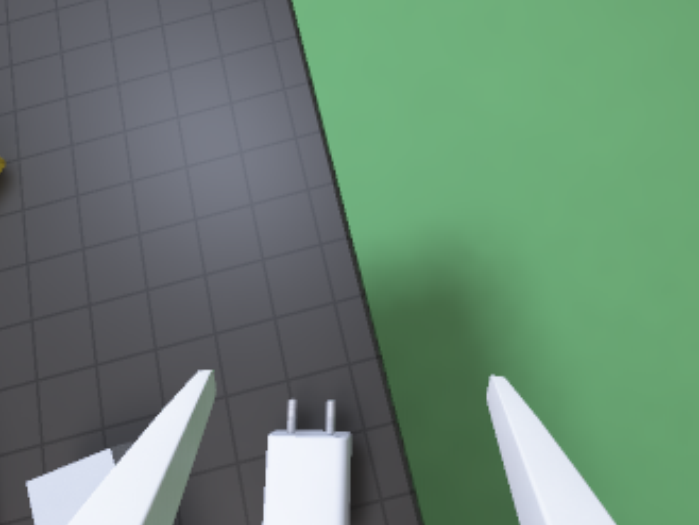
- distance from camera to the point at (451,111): 91.5 centimeters
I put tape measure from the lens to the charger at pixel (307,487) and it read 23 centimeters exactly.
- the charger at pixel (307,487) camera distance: 23 centimeters
